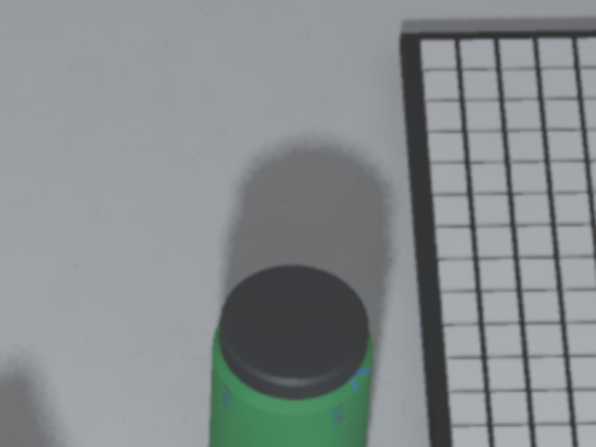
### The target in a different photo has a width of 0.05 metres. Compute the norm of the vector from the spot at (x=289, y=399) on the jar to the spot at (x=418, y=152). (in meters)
approximately 0.24 metres

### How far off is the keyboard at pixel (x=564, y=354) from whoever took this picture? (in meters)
approximately 2.15 metres

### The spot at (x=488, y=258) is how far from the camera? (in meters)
approximately 2.19 metres

